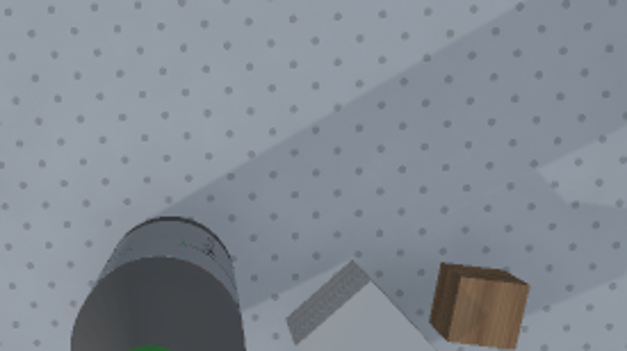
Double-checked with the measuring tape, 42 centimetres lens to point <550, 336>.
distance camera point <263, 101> ~38.7 centimetres.
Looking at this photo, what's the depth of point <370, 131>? ~39.6 centimetres.
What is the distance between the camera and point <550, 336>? 42 centimetres.
